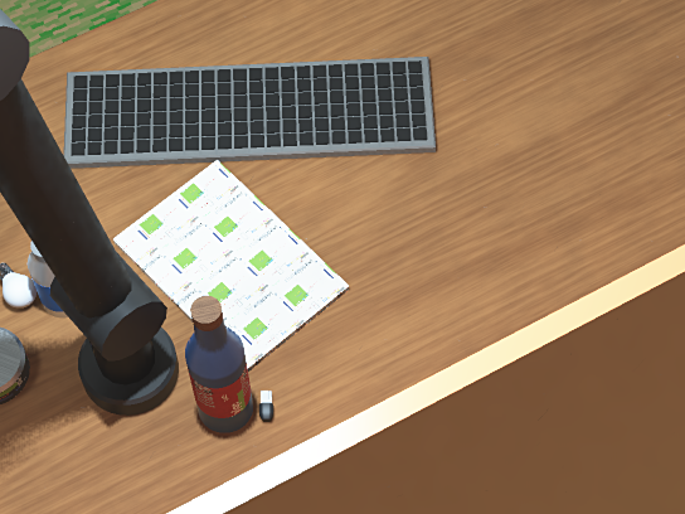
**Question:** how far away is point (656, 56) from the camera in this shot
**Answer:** 1.95 m

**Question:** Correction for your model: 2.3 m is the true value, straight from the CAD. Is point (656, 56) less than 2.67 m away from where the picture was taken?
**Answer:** Yep

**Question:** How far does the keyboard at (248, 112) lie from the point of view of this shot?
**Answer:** 2.24 m

